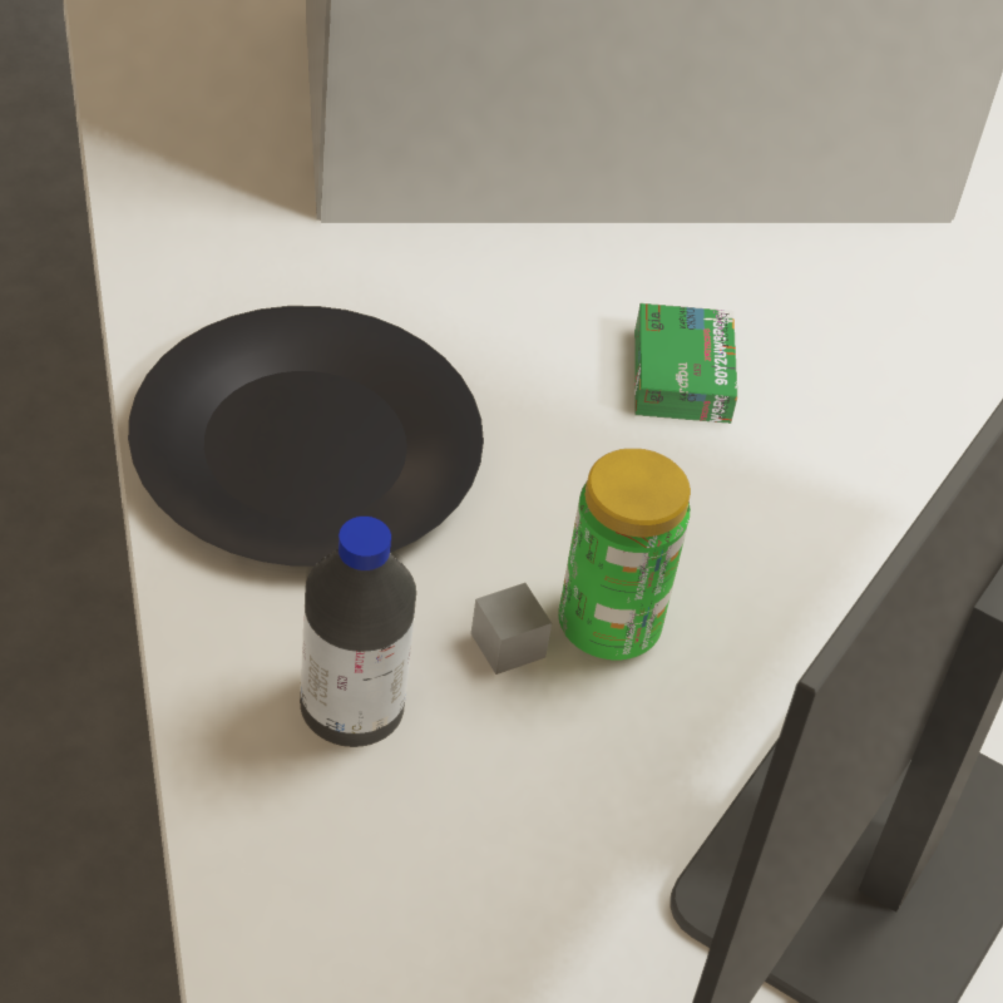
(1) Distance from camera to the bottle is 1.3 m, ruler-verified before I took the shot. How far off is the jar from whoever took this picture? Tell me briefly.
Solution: The jar is at a depth of 1.35 m.
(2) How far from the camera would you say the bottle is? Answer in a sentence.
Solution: Seen from the camera, the bottle lies at a depth of 1.3 m.
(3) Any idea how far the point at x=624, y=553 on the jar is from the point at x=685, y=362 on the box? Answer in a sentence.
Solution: A string stretched from the point at x=624, y=553 on the jar to the point at x=685, y=362 on the box would measure 0.27 m.
